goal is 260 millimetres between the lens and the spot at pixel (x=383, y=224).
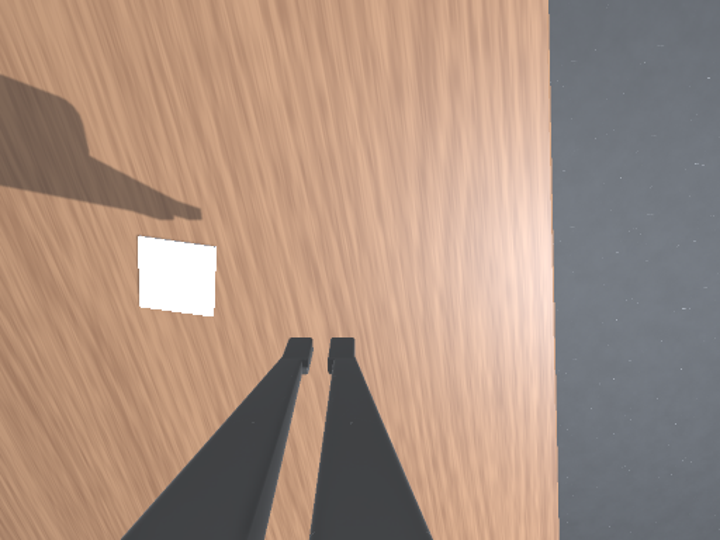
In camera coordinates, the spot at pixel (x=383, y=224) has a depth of 250 millimetres.
